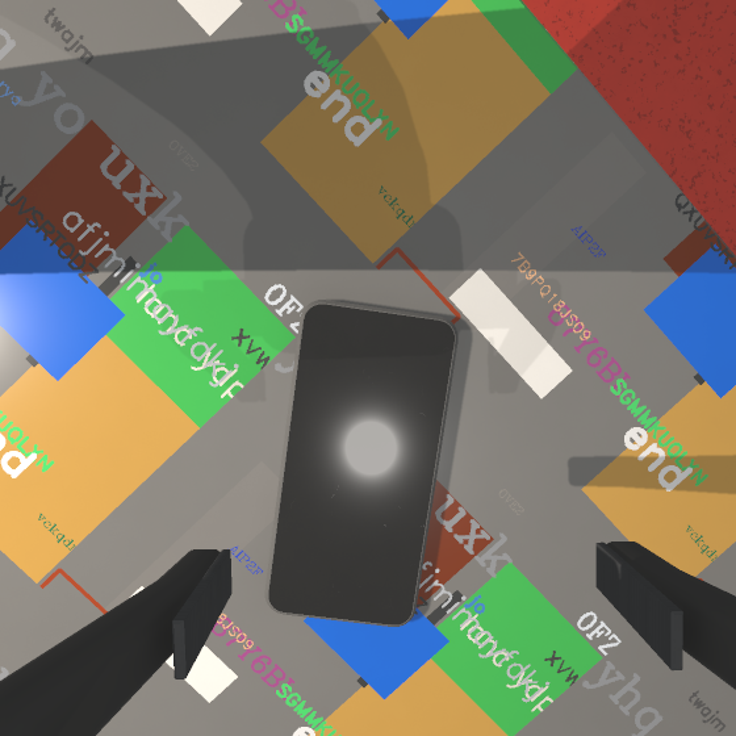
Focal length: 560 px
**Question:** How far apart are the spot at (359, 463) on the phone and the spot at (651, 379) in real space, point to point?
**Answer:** 15cm

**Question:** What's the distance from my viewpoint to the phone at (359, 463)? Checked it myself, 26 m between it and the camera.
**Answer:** About 26cm, going by the photo. Is 26 m a typo?

